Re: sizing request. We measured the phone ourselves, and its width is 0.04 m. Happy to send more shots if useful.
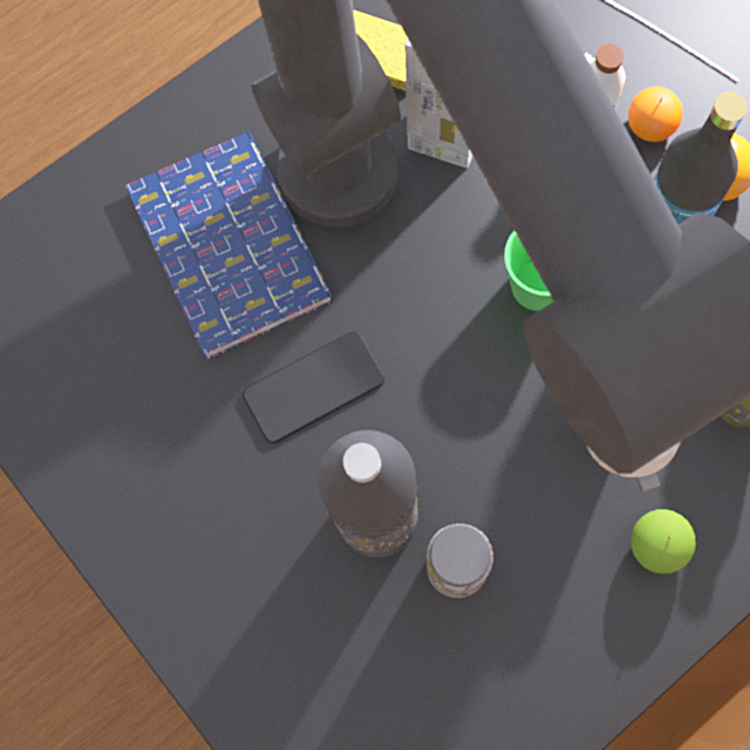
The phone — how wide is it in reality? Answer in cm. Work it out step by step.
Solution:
Actual size: about 4.0 cm (from the question)
No estimate is needed, so the answer is 4.0 cm.
